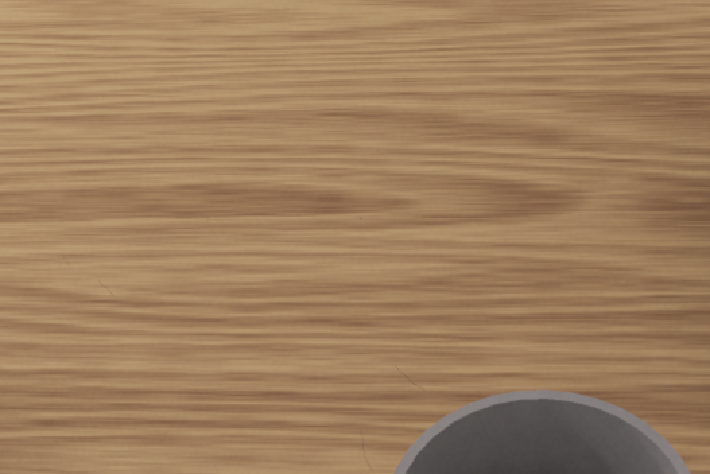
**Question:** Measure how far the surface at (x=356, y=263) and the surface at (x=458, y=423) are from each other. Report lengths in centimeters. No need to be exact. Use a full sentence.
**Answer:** Measured in 3D, the distance from the surface at (x=356, y=263) to the surface at (x=458, y=423) is 15 cm.

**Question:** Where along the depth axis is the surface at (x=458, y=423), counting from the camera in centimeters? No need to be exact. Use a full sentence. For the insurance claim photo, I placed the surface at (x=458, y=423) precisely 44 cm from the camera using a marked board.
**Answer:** The surface at (x=458, y=423) is at a depth of 44 cm.

